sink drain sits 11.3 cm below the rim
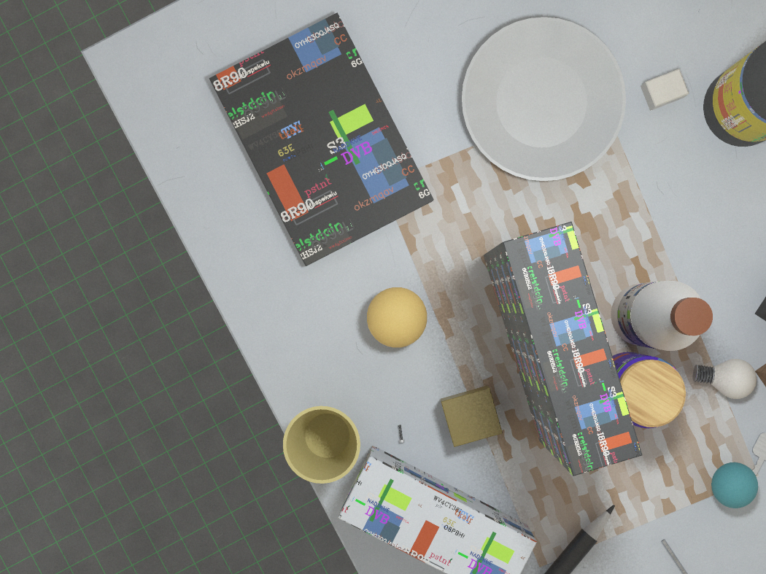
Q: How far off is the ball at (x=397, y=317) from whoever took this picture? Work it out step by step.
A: Physical size ~ 5.5 cm
Endpoints: (367, 317), (427, 317)
Size in pixels = 427 - 367 = 60 px
Focal length ~ 1340 px
Depth = focal length * physical size / size in pixels = 1340 * 5.5 / 60 = 122.8 cm
